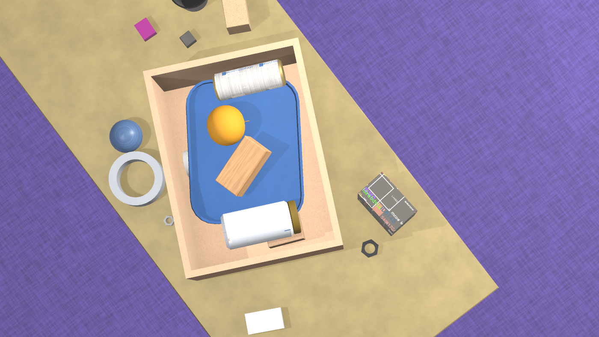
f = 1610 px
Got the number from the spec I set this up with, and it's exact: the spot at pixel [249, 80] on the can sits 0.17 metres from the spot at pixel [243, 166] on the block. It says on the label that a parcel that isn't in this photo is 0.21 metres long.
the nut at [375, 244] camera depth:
3.31 metres.
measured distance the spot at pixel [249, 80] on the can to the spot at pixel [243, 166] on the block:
0.17 metres.
